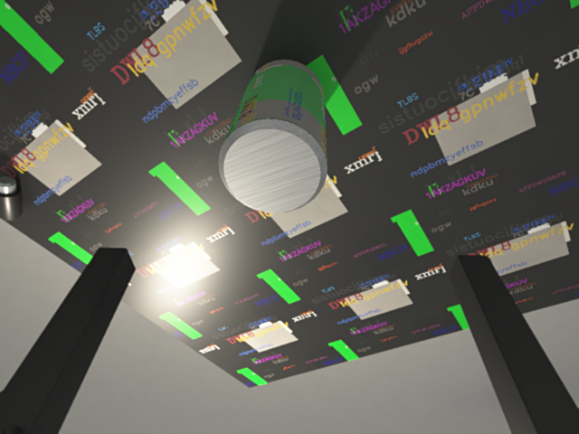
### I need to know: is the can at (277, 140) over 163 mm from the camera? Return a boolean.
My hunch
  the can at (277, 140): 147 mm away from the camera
true

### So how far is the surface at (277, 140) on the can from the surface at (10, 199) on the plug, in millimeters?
336

